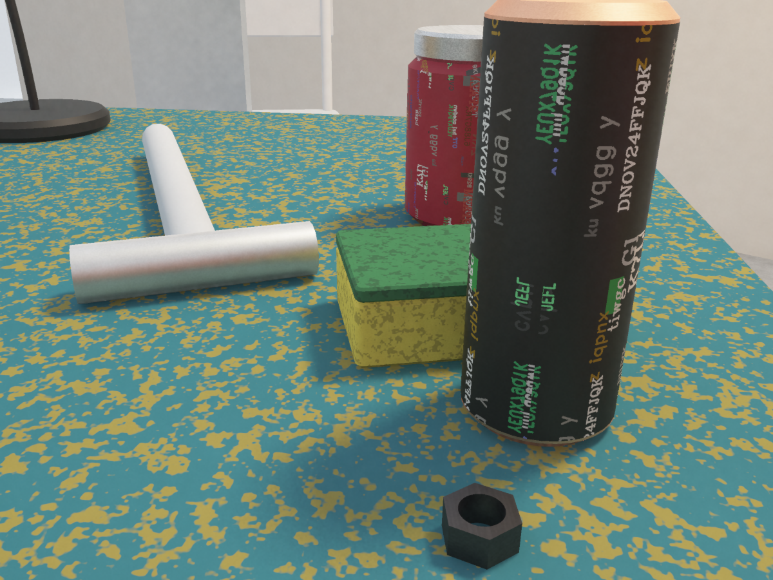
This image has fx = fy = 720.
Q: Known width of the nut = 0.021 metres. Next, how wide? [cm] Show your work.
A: Real span: about 2.1 cm (your figure)
So the width is 2.1 cm.
